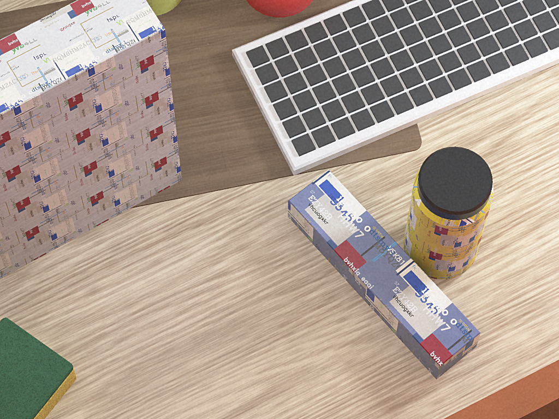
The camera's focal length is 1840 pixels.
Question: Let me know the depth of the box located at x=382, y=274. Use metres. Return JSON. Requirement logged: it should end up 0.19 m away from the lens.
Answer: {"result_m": 1.53}

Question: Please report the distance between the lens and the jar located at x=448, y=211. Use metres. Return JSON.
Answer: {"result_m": 1.44}

